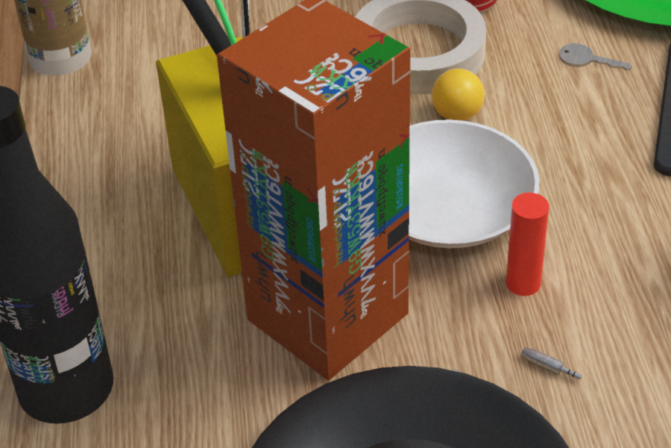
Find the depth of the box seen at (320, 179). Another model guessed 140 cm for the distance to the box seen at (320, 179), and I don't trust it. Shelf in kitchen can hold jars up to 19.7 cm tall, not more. Approximately 72.9 cm.
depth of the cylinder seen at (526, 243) Approximately 86.3 cm.
